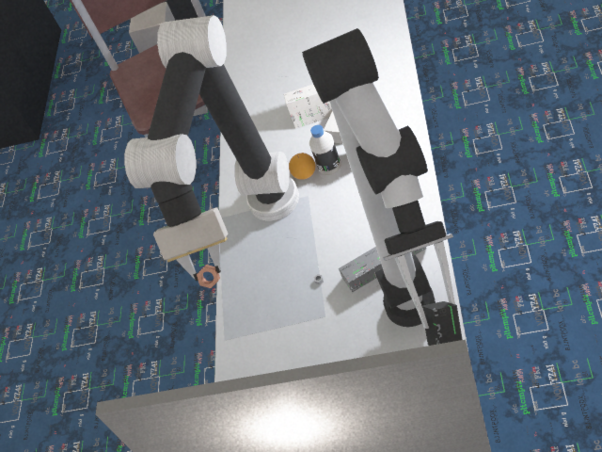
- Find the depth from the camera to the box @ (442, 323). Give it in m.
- Approx. 1.38 meters
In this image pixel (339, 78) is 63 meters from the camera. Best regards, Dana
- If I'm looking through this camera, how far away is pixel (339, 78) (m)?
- About 1.26 meters, going by the photo. Is 63 meters a typo?
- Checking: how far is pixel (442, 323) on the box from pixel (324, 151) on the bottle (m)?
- Approx. 0.8 meters
